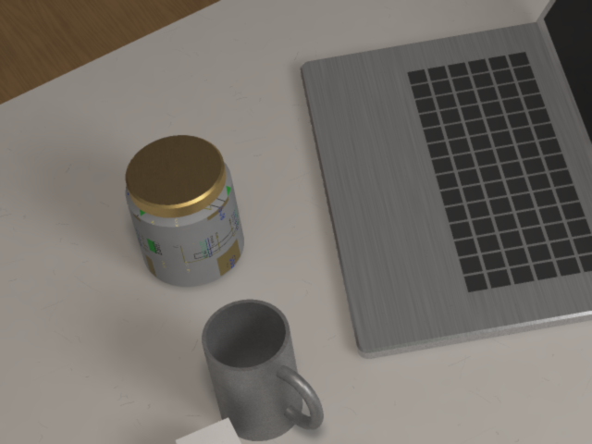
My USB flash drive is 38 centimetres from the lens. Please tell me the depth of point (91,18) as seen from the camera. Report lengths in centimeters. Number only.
238.7
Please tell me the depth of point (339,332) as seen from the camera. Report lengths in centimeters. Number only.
116.4
